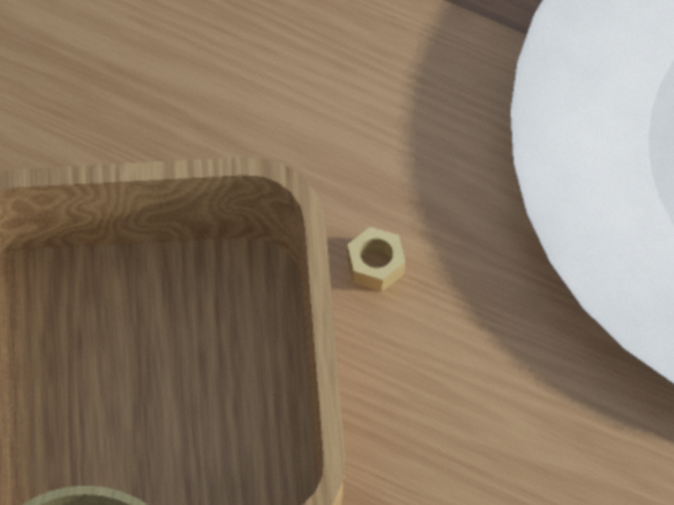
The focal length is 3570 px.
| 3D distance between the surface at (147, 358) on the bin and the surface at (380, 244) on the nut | 0.1 m |
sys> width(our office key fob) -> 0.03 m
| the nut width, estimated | 0.02 m |
